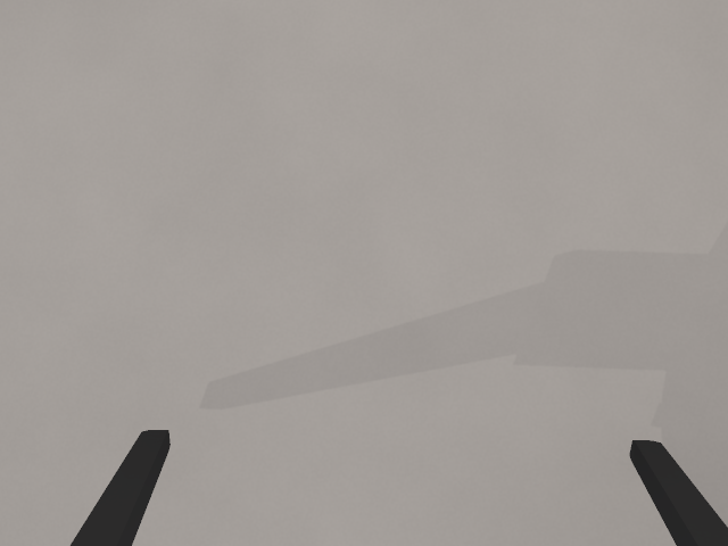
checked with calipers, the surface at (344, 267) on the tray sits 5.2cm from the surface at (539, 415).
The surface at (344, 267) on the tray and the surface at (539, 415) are 5.2cm apart.
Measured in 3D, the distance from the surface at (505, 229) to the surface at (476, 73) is 3.5cm.
